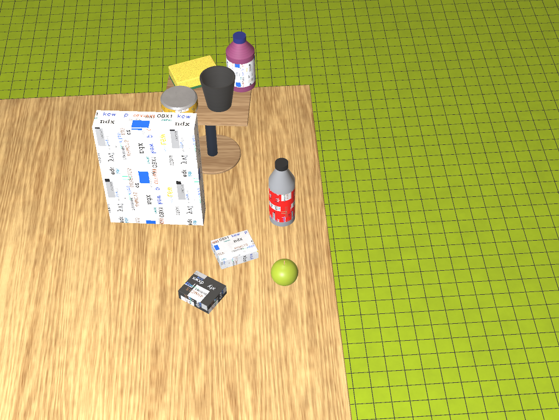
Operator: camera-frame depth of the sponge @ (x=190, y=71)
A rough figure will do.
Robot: 237 centimeters.
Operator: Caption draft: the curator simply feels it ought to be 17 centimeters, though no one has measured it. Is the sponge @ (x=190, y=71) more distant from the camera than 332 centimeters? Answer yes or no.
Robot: no
